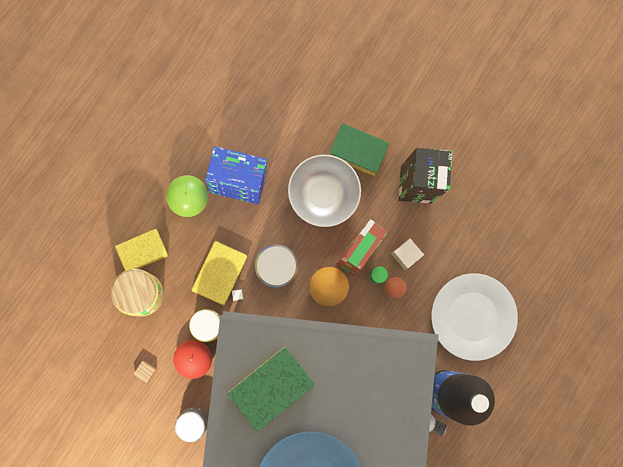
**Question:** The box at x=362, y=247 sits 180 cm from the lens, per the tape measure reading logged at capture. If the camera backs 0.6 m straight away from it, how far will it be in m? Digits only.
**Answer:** 2.4

